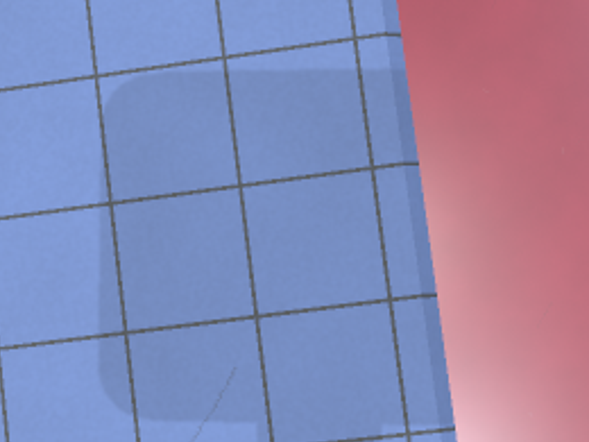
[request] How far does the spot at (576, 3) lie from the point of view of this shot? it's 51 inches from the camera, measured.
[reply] 51 inches
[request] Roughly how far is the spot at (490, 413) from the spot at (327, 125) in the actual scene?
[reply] roughly 40 inches
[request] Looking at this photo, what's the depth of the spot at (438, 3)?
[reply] roughly 51 inches
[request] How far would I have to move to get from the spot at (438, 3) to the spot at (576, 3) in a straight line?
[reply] roughly 4 inches
